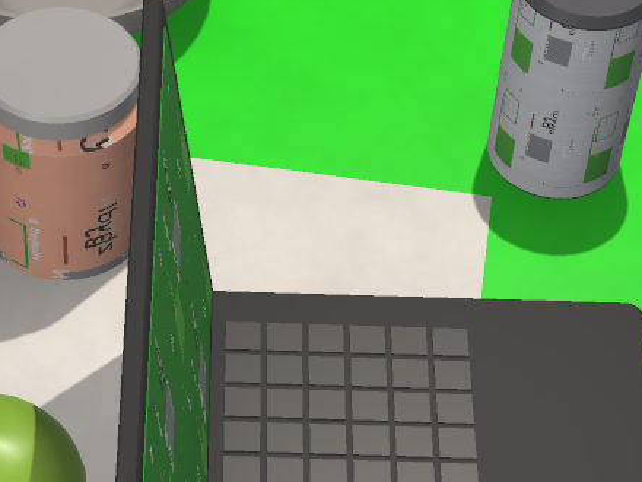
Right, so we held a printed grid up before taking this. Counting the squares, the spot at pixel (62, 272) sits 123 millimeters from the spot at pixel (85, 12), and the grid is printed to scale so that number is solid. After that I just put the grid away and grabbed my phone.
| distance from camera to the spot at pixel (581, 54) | 1008 millimeters |
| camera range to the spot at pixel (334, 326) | 1007 millimeters |
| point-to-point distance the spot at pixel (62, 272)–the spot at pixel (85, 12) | 123 millimeters |
